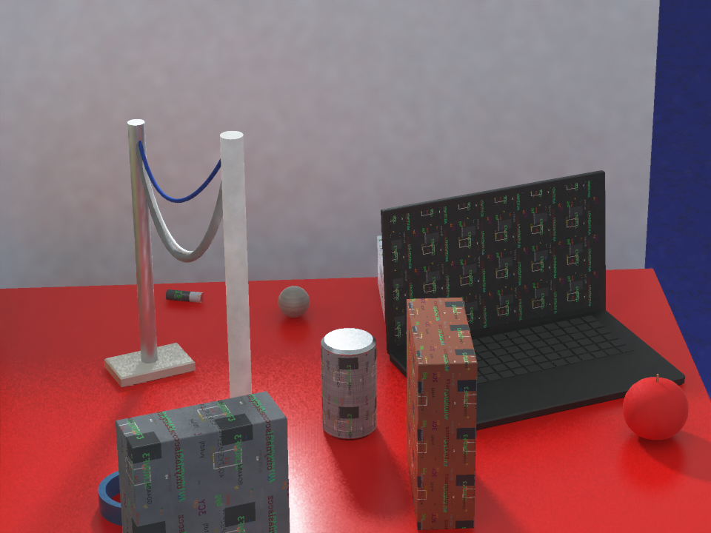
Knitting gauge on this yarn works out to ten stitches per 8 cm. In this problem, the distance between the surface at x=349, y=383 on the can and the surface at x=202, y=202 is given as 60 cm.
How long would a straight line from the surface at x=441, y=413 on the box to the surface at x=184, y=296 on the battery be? ~68 cm
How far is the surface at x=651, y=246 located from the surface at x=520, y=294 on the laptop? ~212 cm
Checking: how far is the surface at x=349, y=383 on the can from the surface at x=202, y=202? 60 cm
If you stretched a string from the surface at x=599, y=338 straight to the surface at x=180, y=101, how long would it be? ~68 cm
